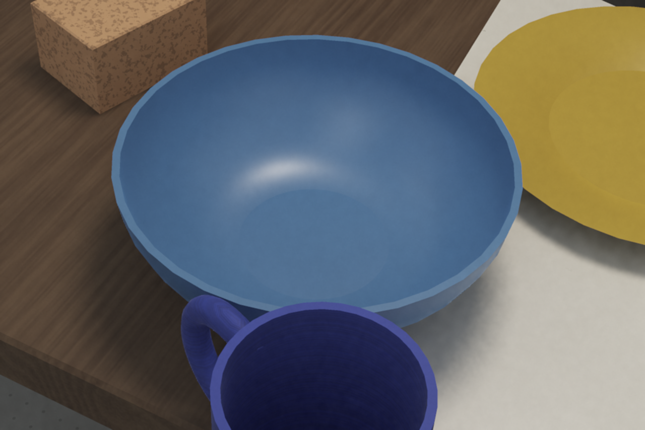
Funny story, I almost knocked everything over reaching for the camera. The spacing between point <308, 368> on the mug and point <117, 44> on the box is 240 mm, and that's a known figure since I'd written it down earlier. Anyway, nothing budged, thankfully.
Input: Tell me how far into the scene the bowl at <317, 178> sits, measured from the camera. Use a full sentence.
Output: The bowl at <317, 178> has a depth from the camera of 580 mm.
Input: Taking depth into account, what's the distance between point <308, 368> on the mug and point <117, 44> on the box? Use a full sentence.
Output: The segment joining point <308, 368> on the mug and point <117, 44> on the box has a length of 240 mm.
